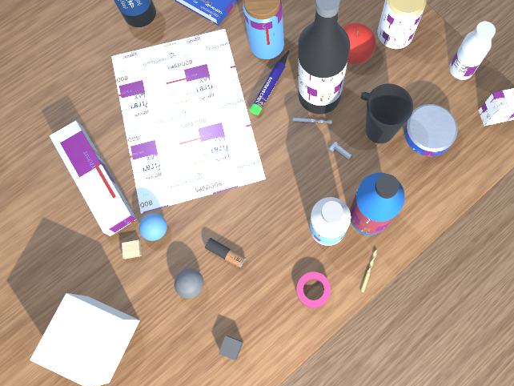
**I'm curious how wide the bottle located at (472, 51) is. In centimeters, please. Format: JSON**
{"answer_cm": 4.3}

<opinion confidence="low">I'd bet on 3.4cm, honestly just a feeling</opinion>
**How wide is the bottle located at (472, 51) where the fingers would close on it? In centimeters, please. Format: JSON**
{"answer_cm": 4.3}

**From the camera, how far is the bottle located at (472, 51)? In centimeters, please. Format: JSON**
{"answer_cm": 90.9}

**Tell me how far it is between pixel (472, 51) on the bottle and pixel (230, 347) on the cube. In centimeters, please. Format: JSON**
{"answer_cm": 59.3}

